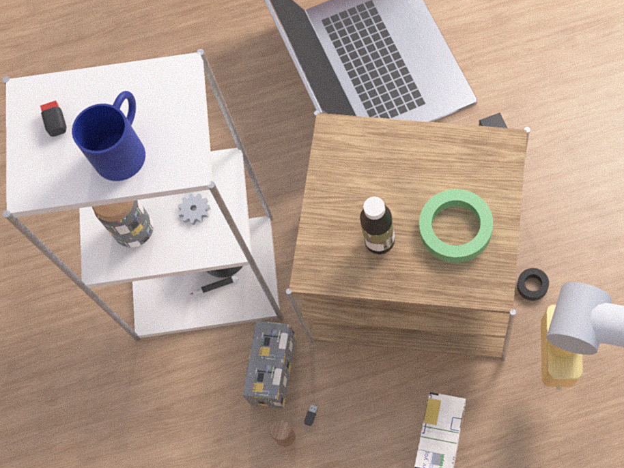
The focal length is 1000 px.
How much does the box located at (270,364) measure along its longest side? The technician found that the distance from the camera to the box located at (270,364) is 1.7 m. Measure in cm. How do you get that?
Distance from the camera = 170.0 cm (your figure)
Opposite edges: (262, 406), (276, 322)
Apparent size = √((276 - 262)² + (406 - 322)²) = 85 px
Actual size = distance from the camera × apparent size / focal length = 170.0 × 85 / 1000 = 14.4 cm
